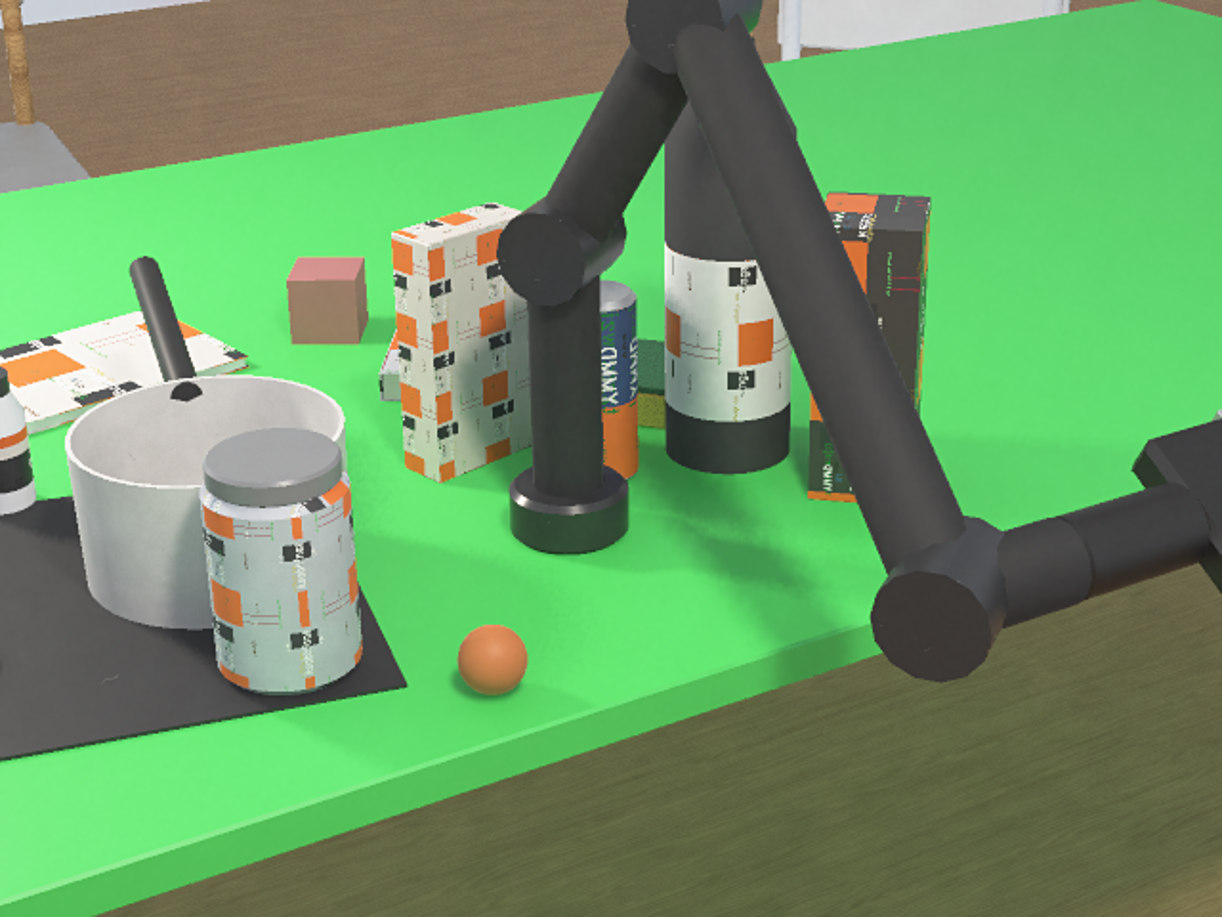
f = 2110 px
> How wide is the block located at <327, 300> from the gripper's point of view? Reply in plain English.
For the block located at <327, 300>, the width is 6 cm.
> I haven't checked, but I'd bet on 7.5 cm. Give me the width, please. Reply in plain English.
The width of the block located at <327, 300> is 6 cm.
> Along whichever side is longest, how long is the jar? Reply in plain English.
The true length of the jar, not its pixel size, is 15 cm.
